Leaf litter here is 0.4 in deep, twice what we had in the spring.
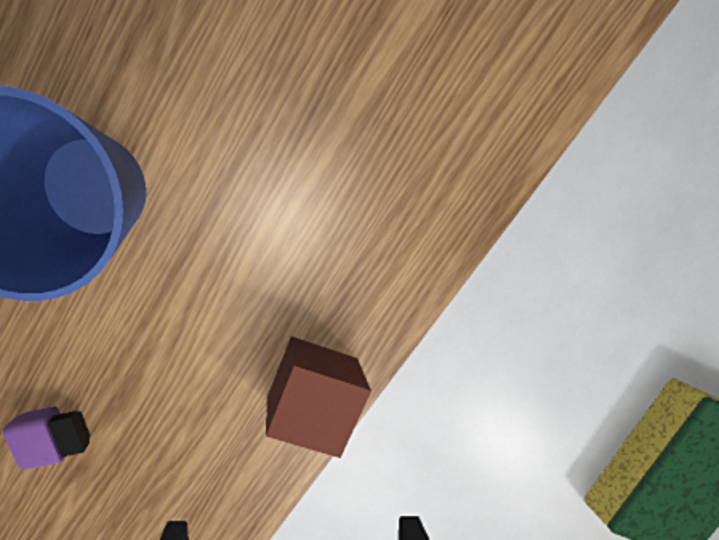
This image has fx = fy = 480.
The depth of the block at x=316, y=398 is 9.6 in.
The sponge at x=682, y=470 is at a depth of 12.2 in.
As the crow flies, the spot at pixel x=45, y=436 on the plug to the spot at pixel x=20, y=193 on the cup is 5.3 in.
